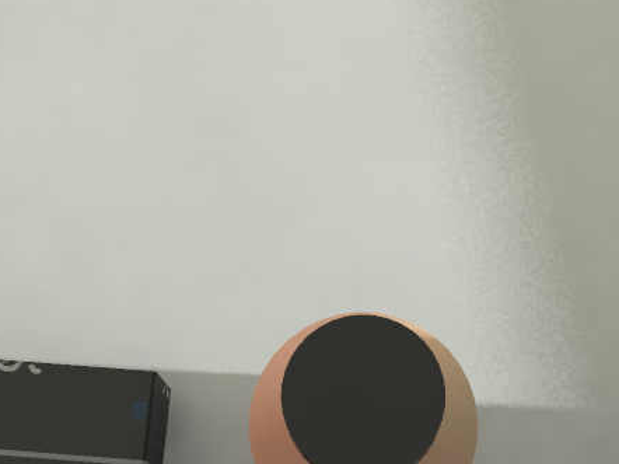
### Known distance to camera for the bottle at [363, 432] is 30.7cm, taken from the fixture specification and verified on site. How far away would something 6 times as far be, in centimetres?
184.2

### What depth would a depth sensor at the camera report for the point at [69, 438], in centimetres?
42.3

